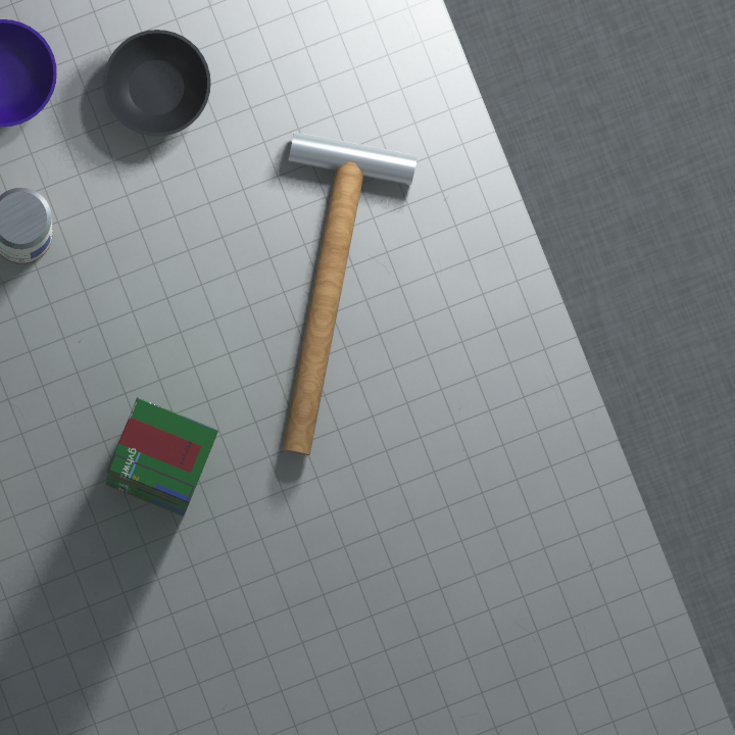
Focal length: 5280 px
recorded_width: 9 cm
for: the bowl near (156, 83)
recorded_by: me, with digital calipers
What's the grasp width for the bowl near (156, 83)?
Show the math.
Actual span = 9.0 cm (your figure)
No estimate is needed, so the answer is 9.0 cm.
